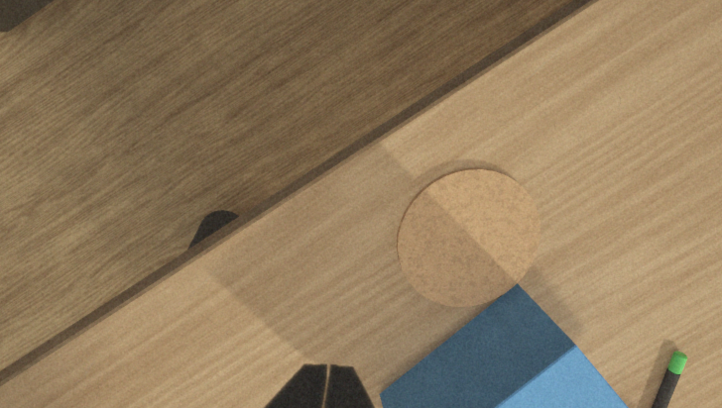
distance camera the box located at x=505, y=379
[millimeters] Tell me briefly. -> The box located at x=505, y=379 sits about 282 millimeters away.
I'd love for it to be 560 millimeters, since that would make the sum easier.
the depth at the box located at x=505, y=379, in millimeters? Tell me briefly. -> About 282 millimeters.
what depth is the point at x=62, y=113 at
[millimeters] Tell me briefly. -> I'd estimate 852 millimeters.
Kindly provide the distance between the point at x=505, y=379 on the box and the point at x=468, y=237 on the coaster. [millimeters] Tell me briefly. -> Straight line: 86 millimeters.
